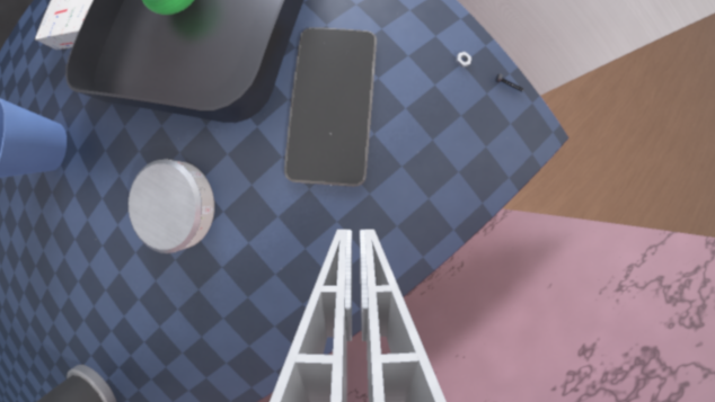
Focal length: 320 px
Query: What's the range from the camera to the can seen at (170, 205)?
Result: About 9.5in.
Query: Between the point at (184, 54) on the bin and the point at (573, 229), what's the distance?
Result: Around 21.2in, point to point.
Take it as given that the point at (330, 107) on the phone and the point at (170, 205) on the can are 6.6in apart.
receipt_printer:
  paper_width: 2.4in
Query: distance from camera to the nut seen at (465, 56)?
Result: The depth is 10.9in.
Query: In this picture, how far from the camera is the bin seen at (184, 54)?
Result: Depth: 10.6in.
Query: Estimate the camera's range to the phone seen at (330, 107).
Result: It's 10.7in away.
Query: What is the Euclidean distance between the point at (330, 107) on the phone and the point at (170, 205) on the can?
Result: It's 6.6in.
